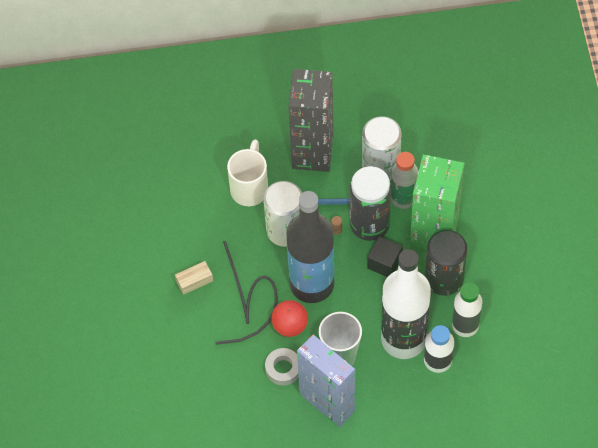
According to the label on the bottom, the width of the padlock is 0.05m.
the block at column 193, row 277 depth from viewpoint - 3.26m
